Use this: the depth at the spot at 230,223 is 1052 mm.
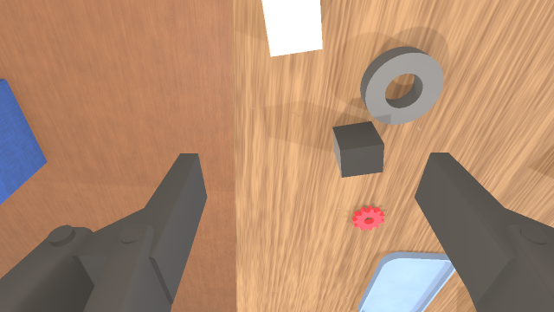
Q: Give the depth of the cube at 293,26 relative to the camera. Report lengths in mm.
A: 149
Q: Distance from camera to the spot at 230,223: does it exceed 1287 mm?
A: no
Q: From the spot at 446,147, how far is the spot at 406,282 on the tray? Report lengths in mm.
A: 197
